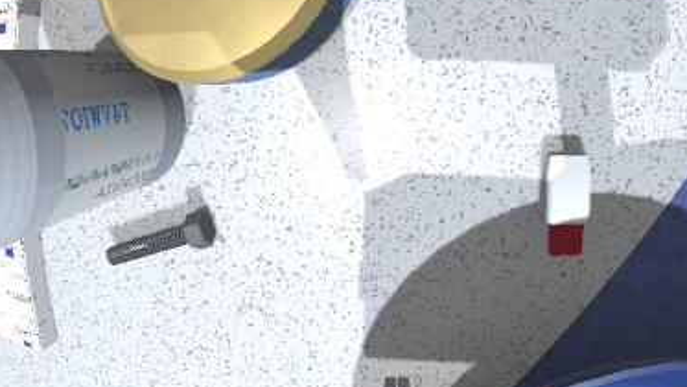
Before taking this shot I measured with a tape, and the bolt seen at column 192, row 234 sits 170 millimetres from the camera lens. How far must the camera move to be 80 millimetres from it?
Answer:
90 millimetres.
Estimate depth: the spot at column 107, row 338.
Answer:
Around 207 millimetres.
